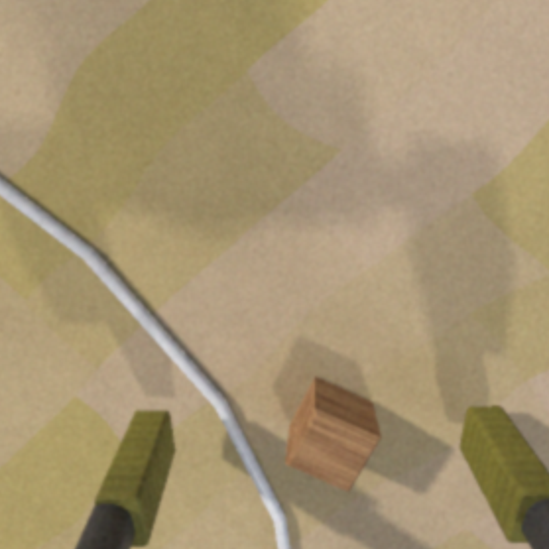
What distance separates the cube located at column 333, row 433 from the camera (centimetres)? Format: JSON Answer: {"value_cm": 11.2}
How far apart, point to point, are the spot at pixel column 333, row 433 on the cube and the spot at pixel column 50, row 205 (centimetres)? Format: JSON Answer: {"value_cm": 10.5}
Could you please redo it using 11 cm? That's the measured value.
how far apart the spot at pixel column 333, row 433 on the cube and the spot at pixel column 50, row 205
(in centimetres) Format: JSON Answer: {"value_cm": 11}
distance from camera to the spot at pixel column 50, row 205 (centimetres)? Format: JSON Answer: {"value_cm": 13}
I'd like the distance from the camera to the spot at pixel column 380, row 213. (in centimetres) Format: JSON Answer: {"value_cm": 12.1}
